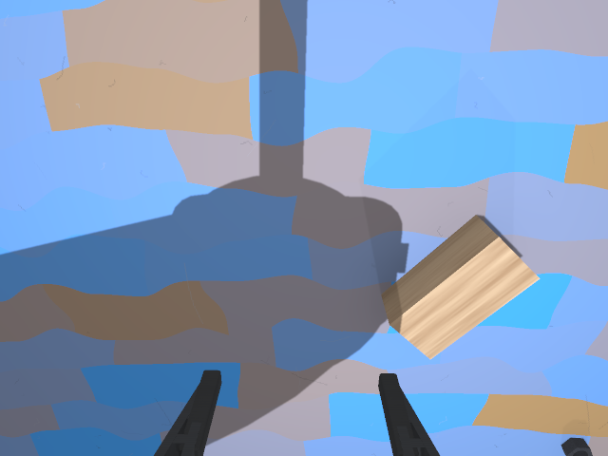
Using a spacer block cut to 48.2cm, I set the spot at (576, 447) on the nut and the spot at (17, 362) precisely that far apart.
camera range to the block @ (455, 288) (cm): 25.7
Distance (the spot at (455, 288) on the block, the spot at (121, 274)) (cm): 24
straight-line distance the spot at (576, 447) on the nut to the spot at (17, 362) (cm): 48.2
